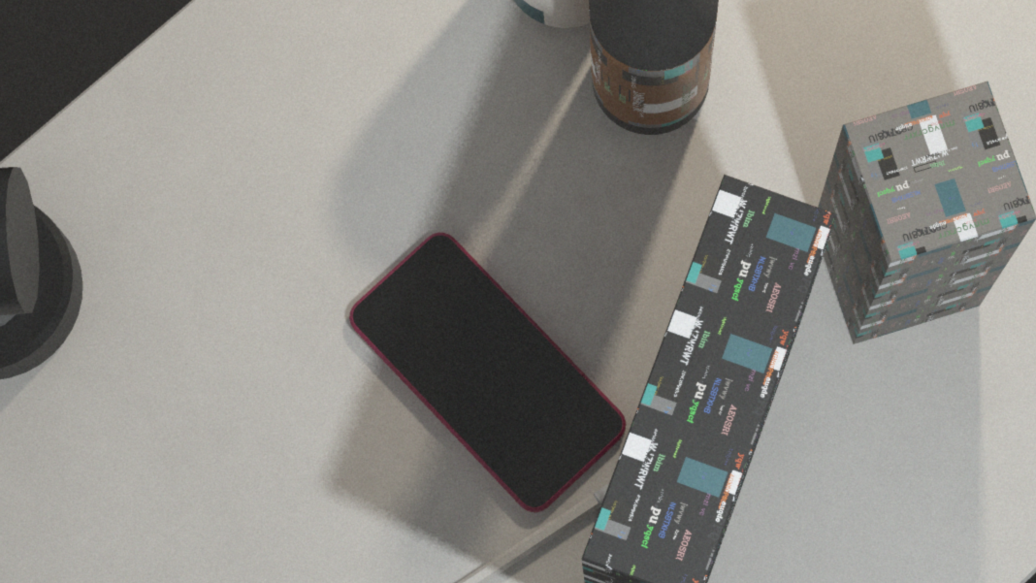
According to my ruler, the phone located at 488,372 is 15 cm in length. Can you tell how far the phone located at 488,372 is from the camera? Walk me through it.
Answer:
True span = 15.0 cm, as given
Opposite edges: (392, 269), (583, 472)
Apparent span = √((583 − 392)² + (472 − 269)²) = 279 px
Focal length ≈ 2620 px
Distance from the camera = focal length × true span ÷ apparent span = 2620 × 15.0 ÷ 279 = 140.9 cm
